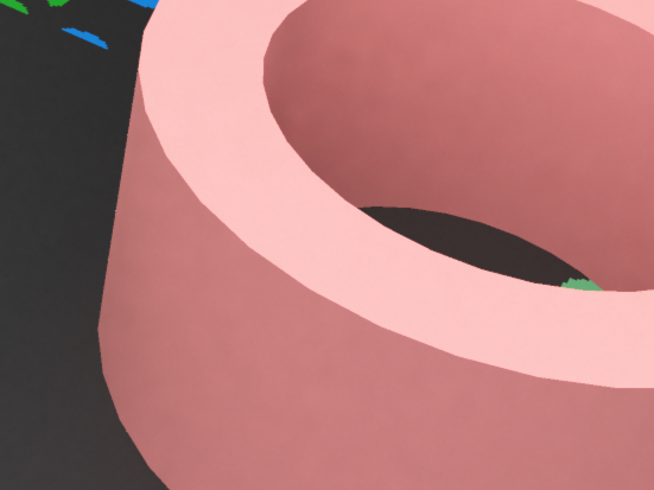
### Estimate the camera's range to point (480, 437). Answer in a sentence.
I'd say 7.6 in.

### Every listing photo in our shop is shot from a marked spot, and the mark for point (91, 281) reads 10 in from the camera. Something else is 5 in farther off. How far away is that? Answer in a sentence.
That would be 15 in.

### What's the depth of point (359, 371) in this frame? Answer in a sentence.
The camera is 7.5 in from point (359, 371).

